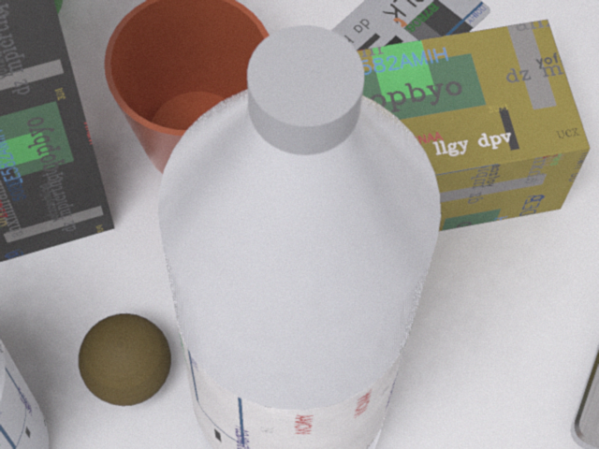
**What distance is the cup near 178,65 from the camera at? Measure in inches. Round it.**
Somewhere near 26 inches.

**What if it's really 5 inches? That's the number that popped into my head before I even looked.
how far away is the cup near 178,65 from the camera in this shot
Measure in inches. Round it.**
Somewhere near 26 inches.

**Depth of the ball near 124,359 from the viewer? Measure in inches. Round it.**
Somewhere near 23 inches.

